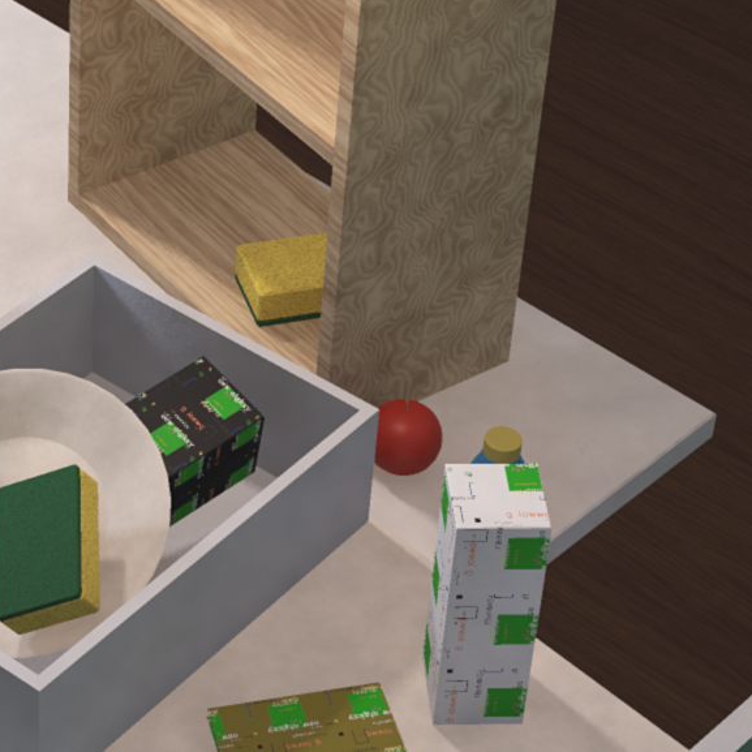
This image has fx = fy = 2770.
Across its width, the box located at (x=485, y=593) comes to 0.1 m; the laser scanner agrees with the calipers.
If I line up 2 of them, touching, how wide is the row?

0.2 m

